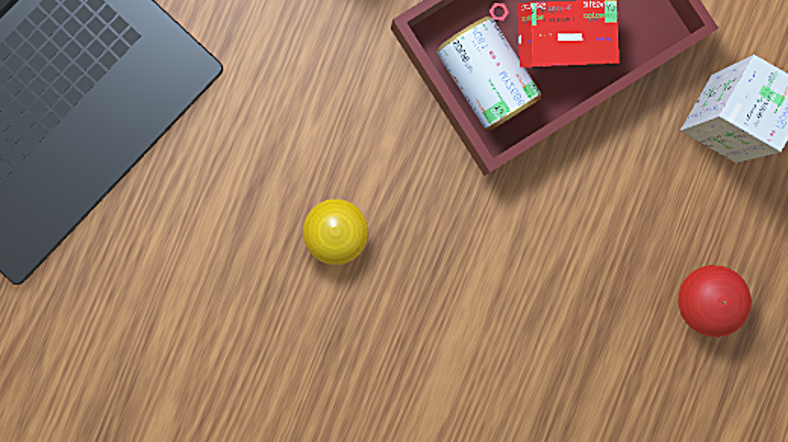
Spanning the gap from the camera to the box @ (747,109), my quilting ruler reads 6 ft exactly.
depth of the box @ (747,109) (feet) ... 6
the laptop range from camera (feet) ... 6.7
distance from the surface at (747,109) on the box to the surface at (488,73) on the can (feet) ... 1
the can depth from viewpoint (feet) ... 6.4
